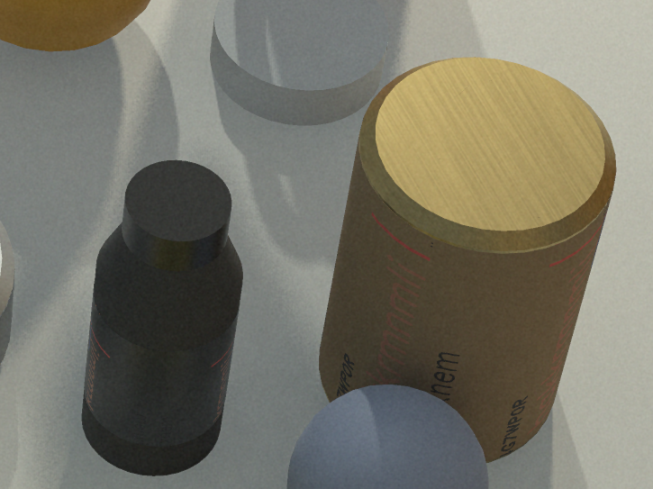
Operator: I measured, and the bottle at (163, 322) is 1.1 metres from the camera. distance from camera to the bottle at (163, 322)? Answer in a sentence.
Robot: That's 1.1 metres.
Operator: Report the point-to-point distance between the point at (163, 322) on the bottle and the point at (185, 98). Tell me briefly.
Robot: 0.206 metres
